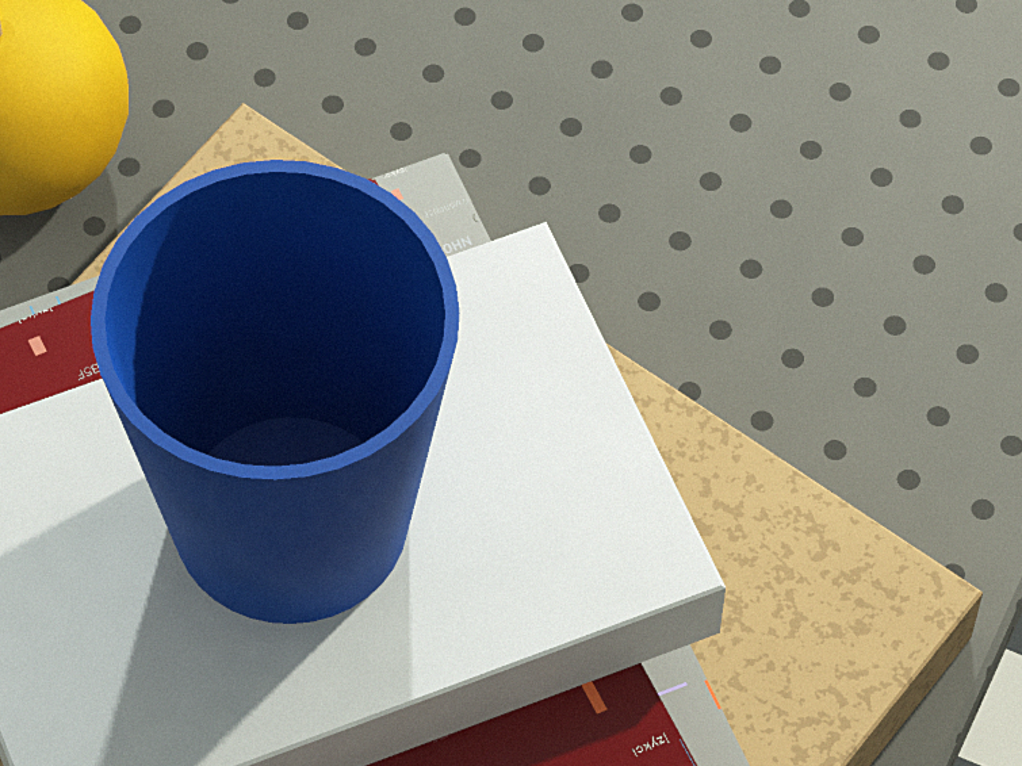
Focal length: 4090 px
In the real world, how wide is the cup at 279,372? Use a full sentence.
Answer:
The width across the cup at 279,372 works out to 74 mm.
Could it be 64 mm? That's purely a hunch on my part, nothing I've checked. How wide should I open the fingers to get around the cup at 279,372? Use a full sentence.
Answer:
The cup at 279,372 measures 74 mm across.
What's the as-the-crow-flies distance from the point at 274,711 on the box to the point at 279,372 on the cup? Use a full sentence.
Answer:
The vector from the point at 274,711 on the box to the point at 279,372 on the cup has a length of 77 mm.
